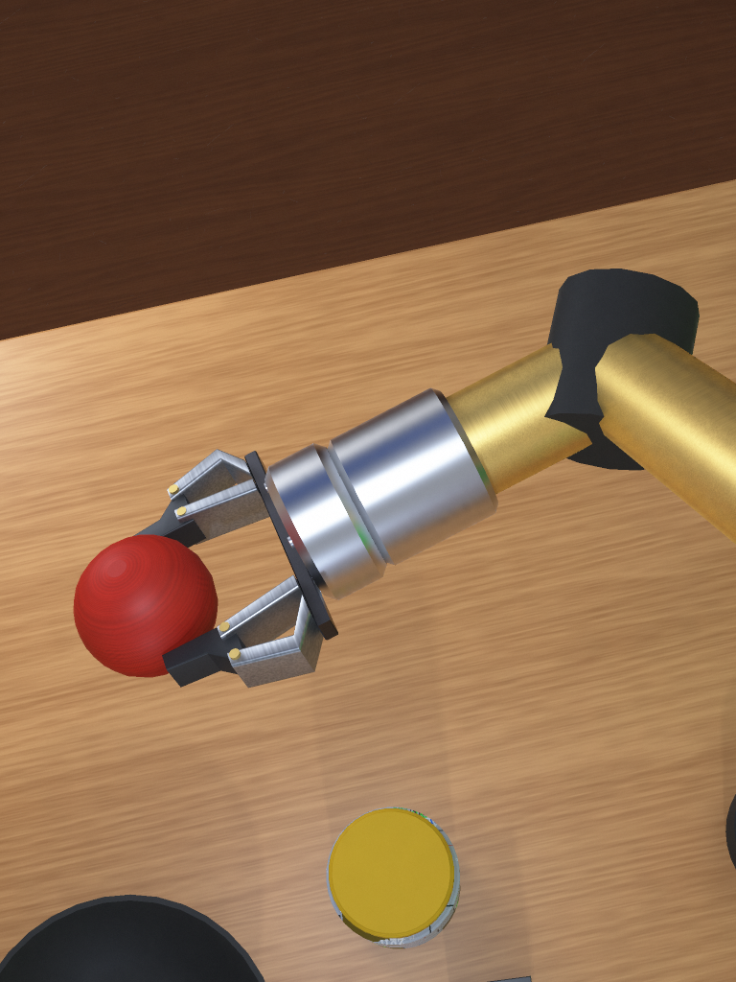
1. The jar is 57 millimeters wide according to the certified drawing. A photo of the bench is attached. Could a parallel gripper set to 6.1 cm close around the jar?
Yes
